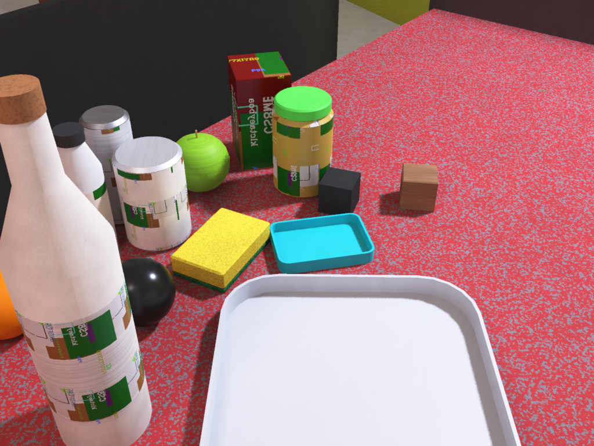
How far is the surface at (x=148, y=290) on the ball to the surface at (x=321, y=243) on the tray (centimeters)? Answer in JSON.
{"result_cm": 21.7}
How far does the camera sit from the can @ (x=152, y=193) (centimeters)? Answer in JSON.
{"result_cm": 66.8}
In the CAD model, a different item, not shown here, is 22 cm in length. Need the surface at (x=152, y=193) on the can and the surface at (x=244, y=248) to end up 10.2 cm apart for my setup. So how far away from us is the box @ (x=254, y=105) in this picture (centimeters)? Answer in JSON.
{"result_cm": 80.1}
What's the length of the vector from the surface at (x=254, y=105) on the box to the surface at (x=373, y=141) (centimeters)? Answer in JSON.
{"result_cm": 20.3}
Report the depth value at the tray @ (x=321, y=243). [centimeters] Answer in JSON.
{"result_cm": 72.5}
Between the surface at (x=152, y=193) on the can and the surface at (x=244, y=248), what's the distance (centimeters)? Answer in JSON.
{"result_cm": 11.2}
